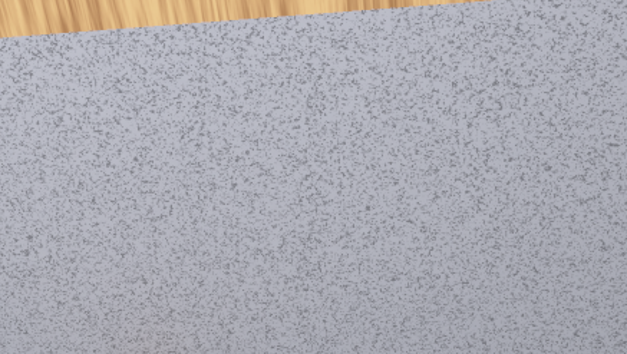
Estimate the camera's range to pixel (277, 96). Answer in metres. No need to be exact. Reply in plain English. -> 1.6 m, roughly.
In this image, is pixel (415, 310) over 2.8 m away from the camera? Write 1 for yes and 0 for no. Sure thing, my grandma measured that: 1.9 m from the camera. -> 0
